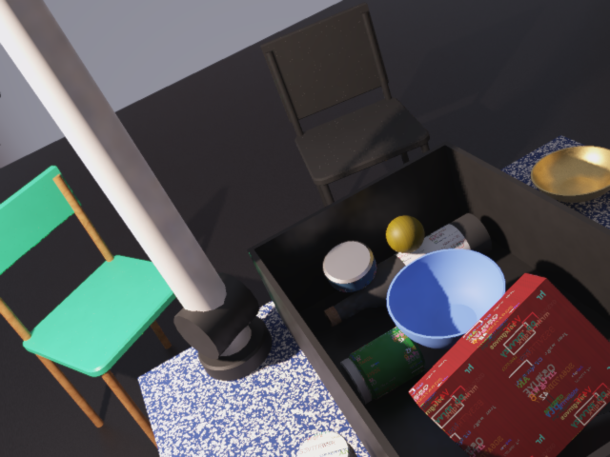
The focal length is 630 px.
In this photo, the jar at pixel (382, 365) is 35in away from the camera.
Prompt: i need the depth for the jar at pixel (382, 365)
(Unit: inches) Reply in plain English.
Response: In camera coordinates, the jar at pixel (382, 365) has a depth of 35in.

